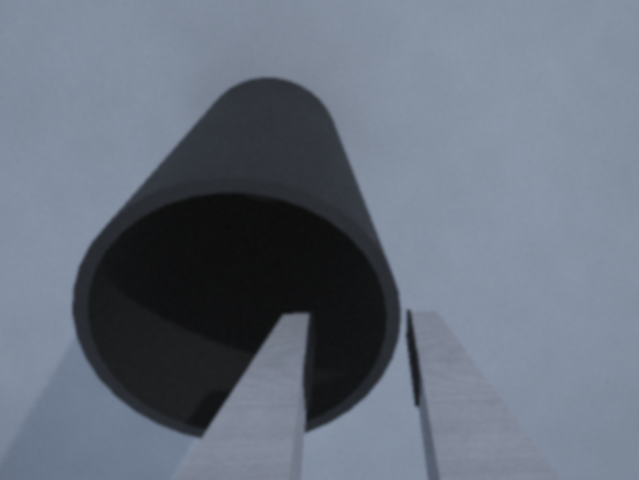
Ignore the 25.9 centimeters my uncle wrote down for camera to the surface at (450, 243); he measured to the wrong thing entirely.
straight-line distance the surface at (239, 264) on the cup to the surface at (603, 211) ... 13.9 centimeters
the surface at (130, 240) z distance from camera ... 15.3 centimeters
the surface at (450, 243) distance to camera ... 24.6 centimeters
